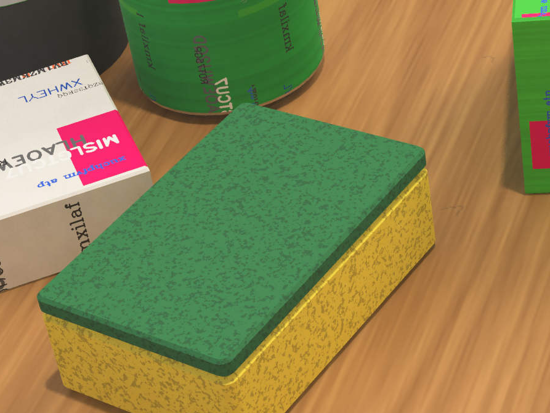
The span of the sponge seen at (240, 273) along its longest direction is 10.8 cm.
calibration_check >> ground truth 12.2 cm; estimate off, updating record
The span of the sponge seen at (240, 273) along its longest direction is 12.2 cm.
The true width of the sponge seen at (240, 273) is 8.3 cm.
